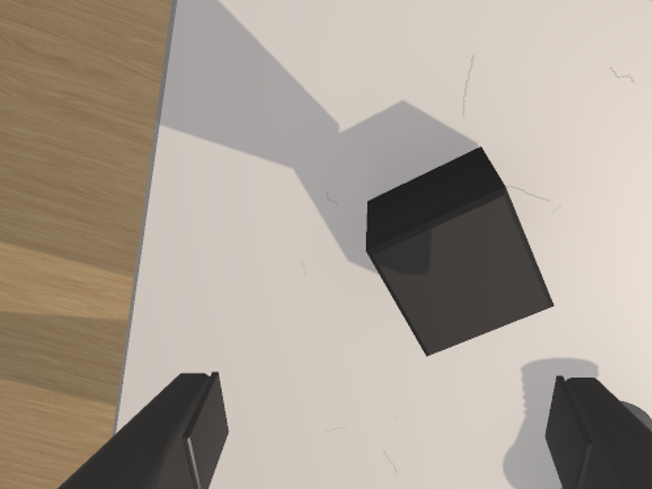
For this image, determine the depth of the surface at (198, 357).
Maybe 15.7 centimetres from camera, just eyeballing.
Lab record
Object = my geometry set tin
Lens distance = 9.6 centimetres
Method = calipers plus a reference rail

20.7 centimetres

